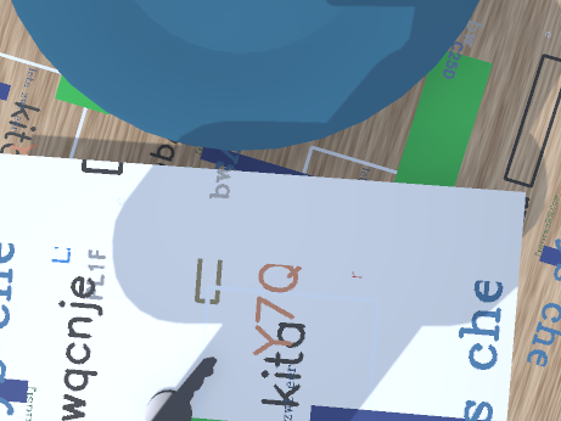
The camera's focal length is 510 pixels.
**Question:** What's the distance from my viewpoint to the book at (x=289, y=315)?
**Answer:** Maybe 0.199 m.

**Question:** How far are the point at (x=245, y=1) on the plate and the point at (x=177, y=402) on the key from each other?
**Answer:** Roughly 0.17 m.

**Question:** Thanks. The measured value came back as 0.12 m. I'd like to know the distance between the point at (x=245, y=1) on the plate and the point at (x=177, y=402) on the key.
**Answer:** According to the information above, 0.12 m.

